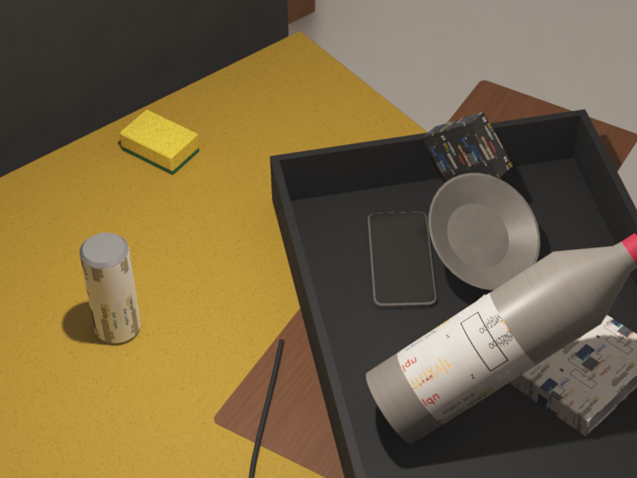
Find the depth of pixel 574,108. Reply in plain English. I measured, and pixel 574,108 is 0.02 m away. 0.02 m can't be right. It looks like about 3.13 m.
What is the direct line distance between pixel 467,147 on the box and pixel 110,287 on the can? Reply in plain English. I'd say 0.45 m.
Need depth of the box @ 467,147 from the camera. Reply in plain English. That's 1.65 m.
